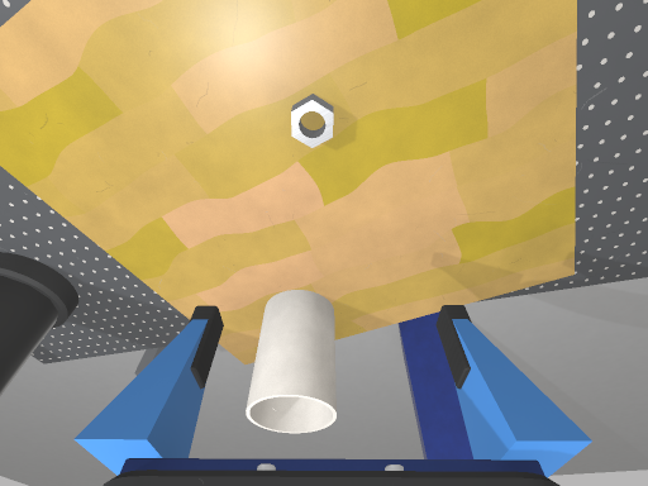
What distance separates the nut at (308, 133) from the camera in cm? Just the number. 21
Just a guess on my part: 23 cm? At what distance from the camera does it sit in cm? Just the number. 21
